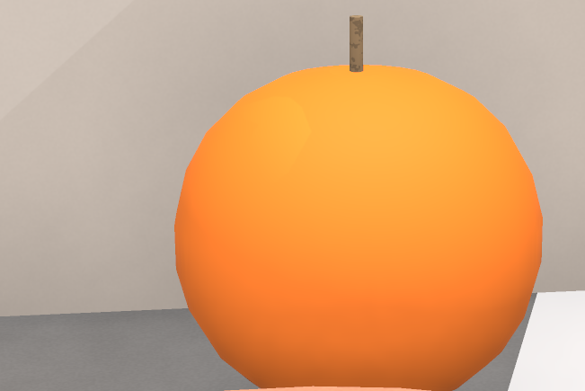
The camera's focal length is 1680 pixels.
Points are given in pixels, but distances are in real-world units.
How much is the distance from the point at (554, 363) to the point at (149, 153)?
about 9.8 cm
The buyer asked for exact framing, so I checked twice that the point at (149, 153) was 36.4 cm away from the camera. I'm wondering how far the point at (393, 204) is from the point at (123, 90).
about 9.5 cm
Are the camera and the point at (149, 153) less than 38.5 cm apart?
yes
